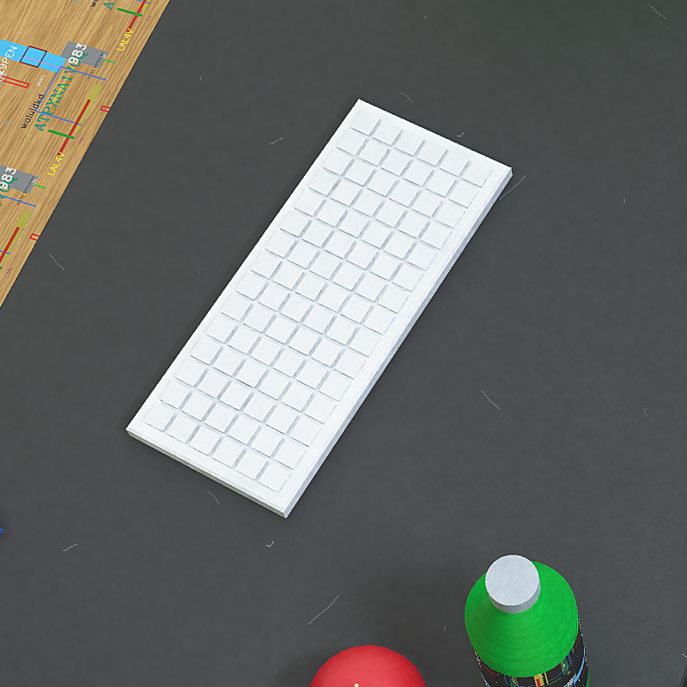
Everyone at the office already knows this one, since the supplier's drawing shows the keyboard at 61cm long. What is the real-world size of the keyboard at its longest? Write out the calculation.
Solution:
True size ≈ 61.0 cm (your figure)
No estimate is needed, so the answer is 61.0 cm.
